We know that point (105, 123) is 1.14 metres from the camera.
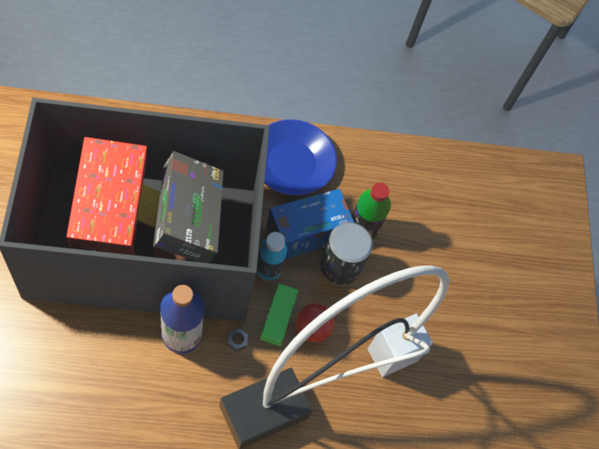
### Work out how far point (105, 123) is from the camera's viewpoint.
1.14 metres

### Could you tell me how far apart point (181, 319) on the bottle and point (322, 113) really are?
Roughly 1.21 metres

